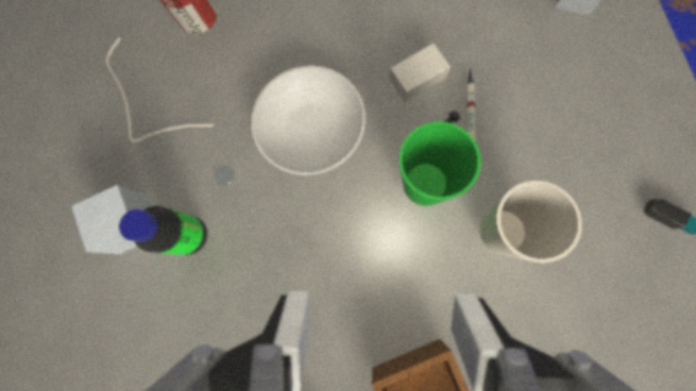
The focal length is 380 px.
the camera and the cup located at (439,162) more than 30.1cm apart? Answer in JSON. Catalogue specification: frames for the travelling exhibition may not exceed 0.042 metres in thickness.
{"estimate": true}
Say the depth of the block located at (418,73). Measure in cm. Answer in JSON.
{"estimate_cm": 45.2}
